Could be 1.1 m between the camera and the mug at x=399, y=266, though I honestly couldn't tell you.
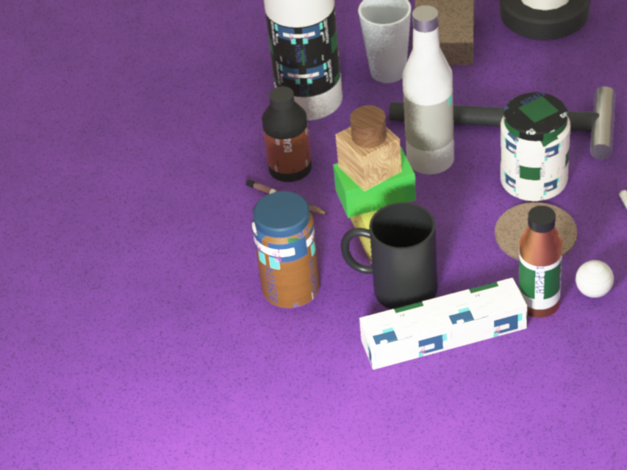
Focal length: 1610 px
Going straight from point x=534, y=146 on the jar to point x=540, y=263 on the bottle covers 0.2 m.
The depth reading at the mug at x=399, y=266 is 1.8 m.
